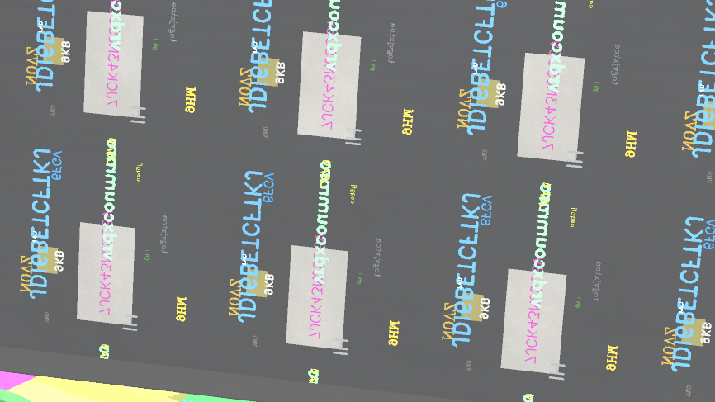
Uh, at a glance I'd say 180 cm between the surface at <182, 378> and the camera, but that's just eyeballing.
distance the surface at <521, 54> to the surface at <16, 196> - 22.4 cm
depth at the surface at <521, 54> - 112.6 cm
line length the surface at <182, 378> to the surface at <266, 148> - 11 cm
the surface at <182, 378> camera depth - 118.9 cm
